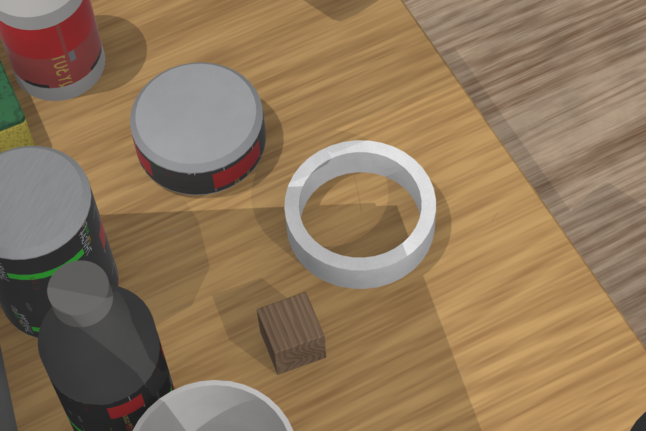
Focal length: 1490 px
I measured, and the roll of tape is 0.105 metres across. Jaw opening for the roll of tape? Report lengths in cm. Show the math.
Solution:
True span = 10.5 cm (given)
No estimate is needed, so the answer is 10.5 cm.
